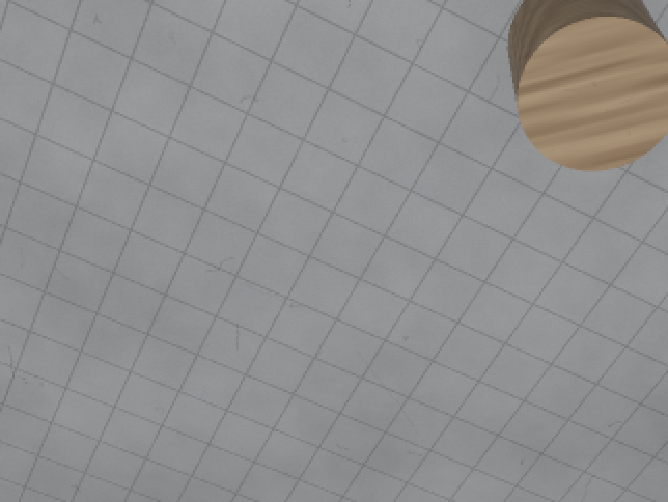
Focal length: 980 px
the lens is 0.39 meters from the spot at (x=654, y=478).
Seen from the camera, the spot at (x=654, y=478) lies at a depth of 0.39 meters.
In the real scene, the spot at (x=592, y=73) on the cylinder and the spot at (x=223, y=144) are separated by 0.13 meters, point to point.
